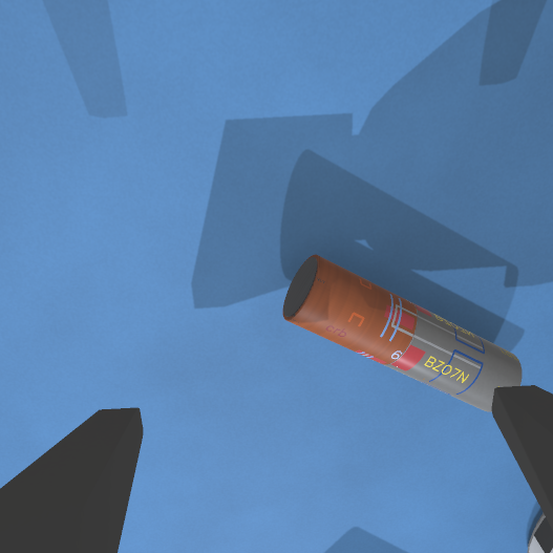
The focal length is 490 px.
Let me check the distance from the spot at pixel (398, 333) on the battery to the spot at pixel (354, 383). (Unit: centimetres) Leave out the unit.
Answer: 3.3
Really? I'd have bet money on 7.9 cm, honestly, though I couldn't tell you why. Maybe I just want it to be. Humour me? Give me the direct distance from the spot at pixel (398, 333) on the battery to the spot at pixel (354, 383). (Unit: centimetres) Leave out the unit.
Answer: 3.3
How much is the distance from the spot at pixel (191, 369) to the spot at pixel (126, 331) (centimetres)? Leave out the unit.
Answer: 2.2
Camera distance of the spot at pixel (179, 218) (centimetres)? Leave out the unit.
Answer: 12.4
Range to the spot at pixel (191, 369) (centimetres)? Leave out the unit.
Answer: 14.2
